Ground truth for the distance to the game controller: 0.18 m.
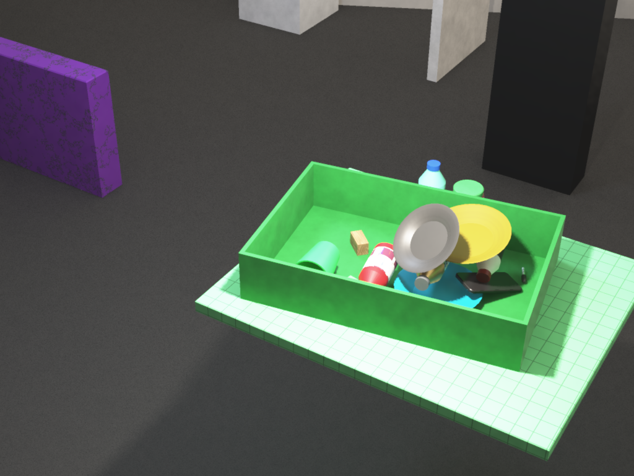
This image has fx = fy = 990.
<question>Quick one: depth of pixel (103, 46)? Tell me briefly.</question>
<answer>Looks like 4.91 m.</answer>
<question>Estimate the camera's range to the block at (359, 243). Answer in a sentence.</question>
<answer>It's about 2.22 m away.</answer>
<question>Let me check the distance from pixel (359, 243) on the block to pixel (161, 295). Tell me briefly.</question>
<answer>Close to 1.25 m.</answer>
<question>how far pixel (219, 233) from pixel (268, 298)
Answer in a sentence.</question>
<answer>It's about 1.55 m.</answer>
